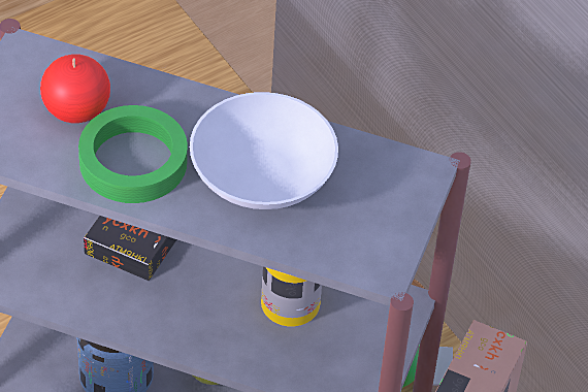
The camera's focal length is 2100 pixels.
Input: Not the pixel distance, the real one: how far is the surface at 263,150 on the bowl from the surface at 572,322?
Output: 0.8 metres
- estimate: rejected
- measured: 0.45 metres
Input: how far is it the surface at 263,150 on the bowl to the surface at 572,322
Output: 0.45 metres
